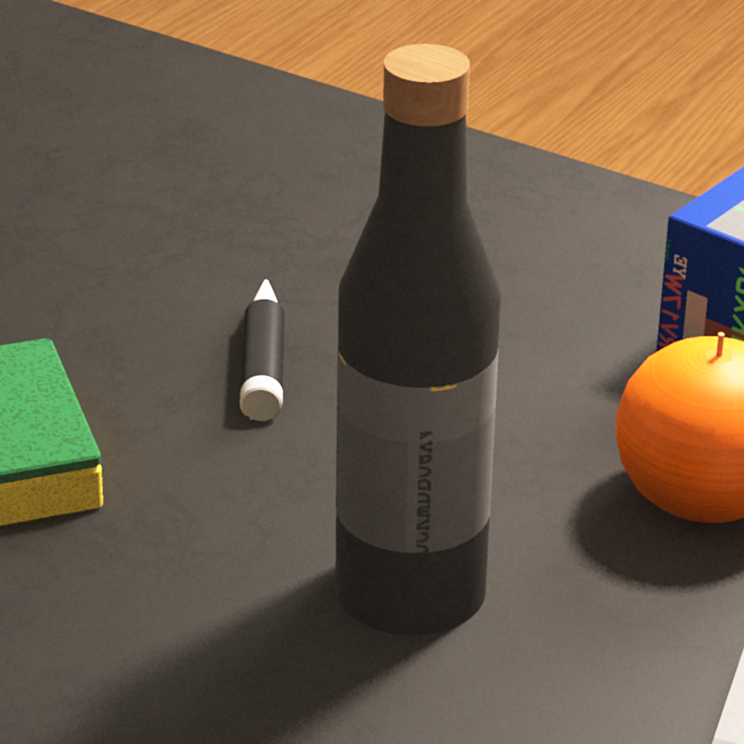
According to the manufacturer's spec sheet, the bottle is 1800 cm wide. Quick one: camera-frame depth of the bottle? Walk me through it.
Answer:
1800 cm can't be right, so I'll go by the picture.
Physical size: about 5.9 cm
Edges: (337, 337), (497, 341)
Size in pixels = sqrt((497 - 337)^2 + (341 - 337)^2) = 160 px
Focal length: about 2580 px
Distance = focal length * physical size / size in pixels = 2580 * 5.9 / 160 = 95.1 cm
